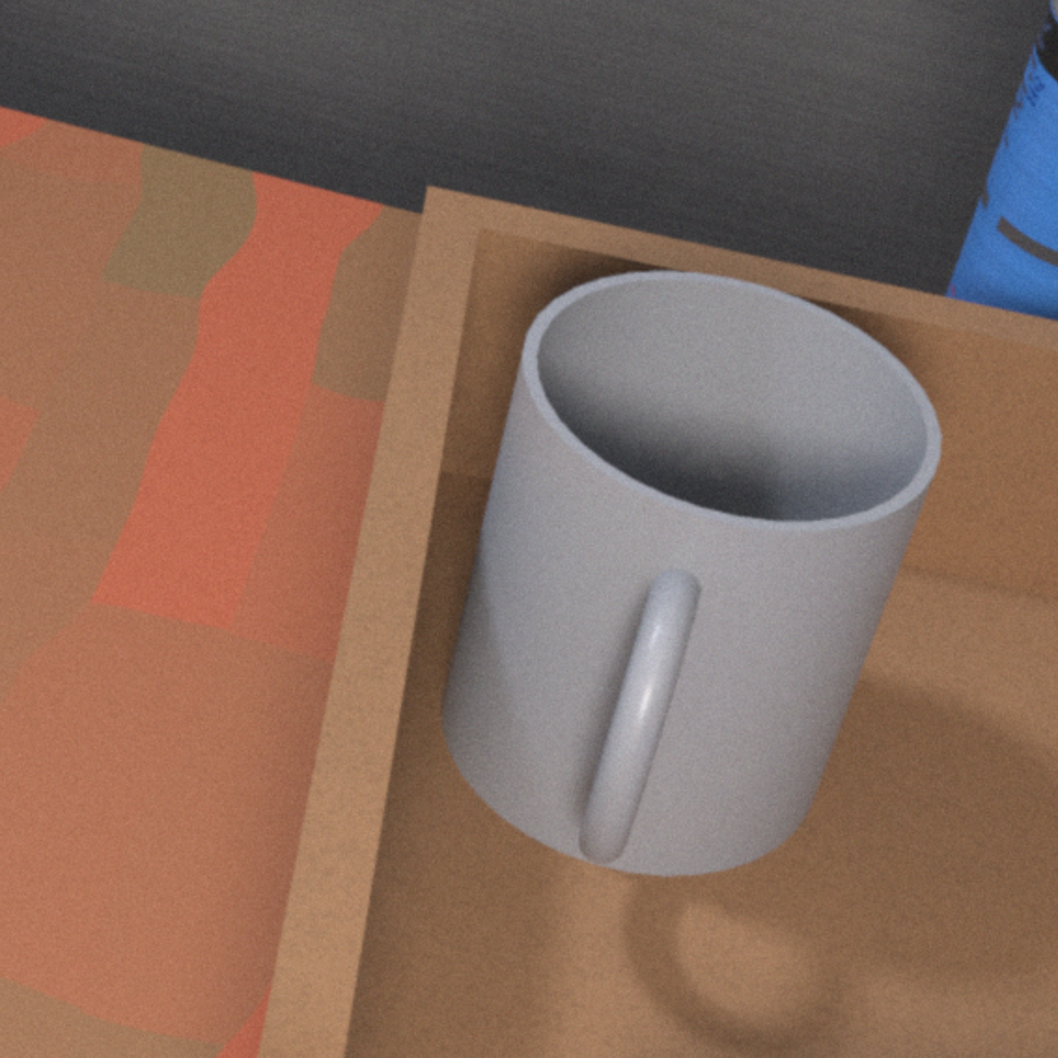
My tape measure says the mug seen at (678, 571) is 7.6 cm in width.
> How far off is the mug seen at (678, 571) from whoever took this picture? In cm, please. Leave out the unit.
46.2
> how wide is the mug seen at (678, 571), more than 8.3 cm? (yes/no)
No.
